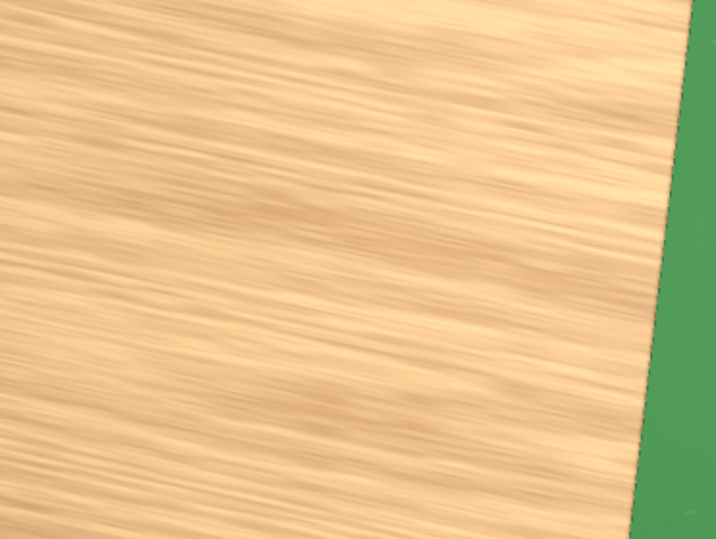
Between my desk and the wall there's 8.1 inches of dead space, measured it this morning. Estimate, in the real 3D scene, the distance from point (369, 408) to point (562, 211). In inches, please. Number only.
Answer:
2.6
